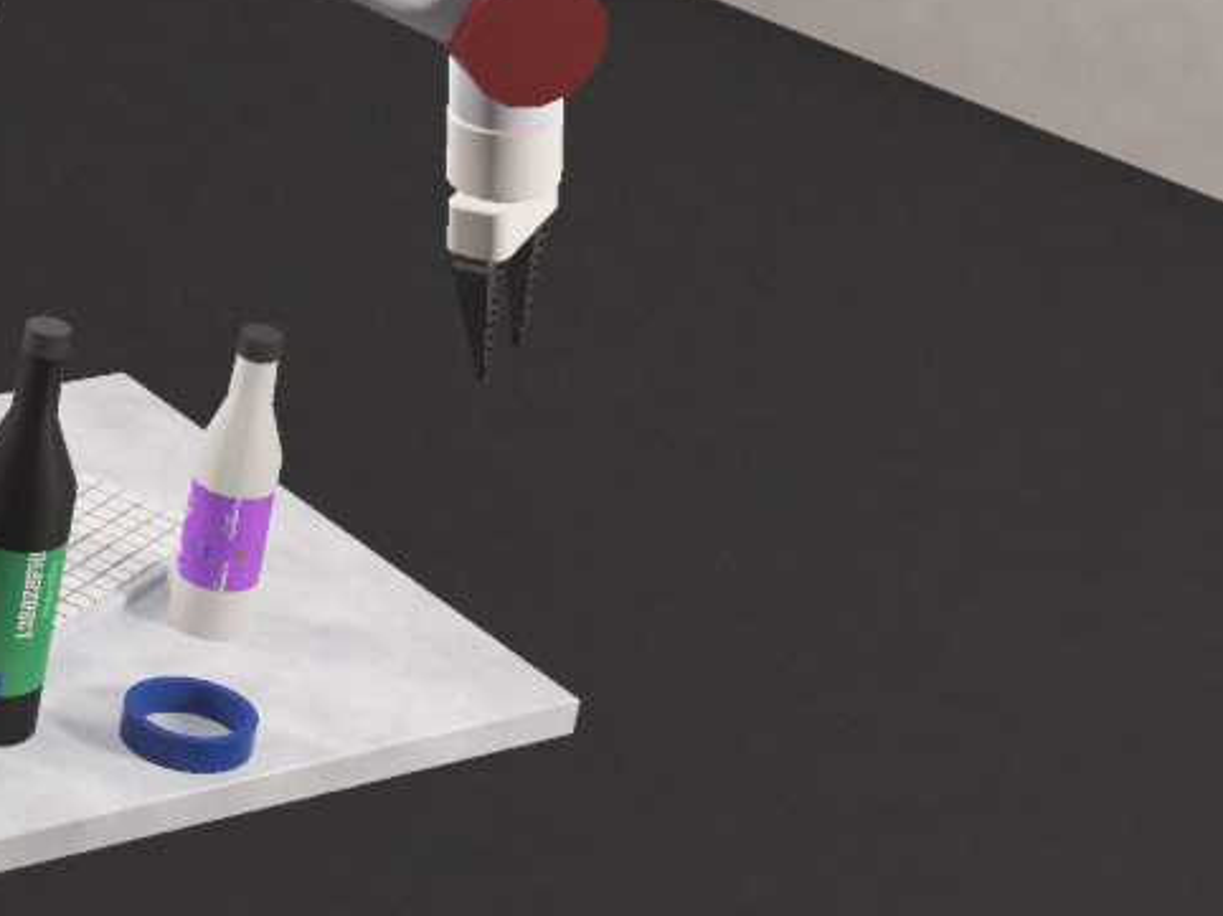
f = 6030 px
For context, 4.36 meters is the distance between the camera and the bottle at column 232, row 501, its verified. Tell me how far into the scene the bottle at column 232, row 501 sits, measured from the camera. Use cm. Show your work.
Depth = 436.0 cm (given)
So the depth is 436.0 cm.
